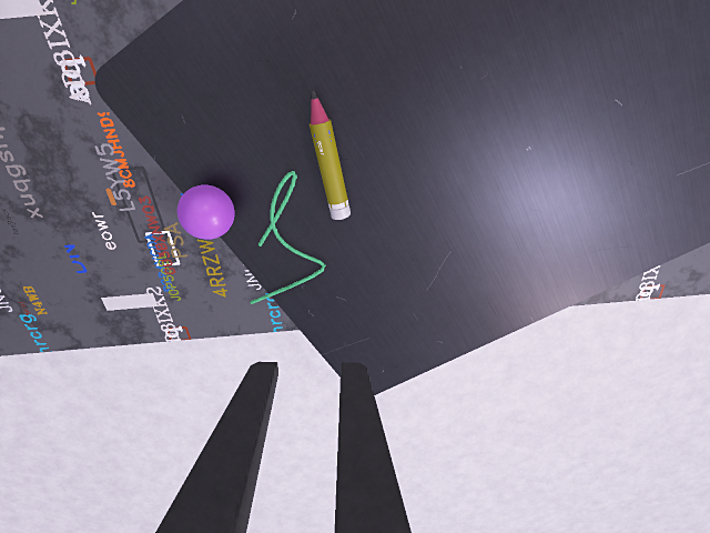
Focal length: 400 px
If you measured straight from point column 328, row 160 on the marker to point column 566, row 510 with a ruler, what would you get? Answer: 271.5 centimetres
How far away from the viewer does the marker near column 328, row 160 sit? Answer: 28.4 centimetres
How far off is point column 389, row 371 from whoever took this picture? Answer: 40.4 centimetres
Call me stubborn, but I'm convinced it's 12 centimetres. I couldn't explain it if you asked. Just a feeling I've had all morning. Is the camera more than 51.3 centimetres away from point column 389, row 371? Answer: no
